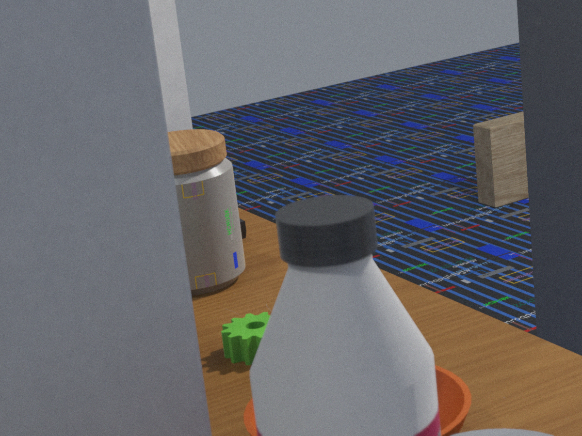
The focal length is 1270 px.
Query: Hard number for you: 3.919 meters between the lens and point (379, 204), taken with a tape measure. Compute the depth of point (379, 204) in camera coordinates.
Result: 3.919 meters
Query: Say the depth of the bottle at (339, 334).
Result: approx. 0.374 meters
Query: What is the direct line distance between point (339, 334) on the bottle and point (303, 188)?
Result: approx. 3.816 meters
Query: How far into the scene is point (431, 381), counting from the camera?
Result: approx. 0.388 meters
